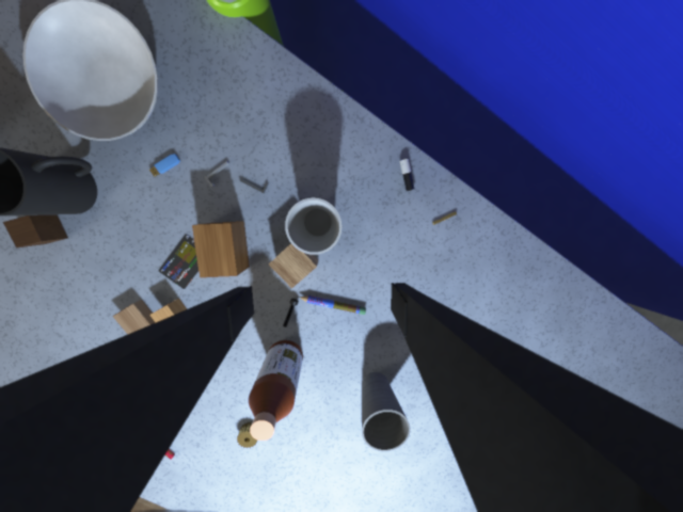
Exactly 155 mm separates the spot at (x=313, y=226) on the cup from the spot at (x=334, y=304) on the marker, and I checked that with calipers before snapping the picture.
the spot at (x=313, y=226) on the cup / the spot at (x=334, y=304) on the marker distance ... 155 mm.
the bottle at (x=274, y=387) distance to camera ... 385 mm.
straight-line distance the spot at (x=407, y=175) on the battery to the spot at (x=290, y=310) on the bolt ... 332 mm.
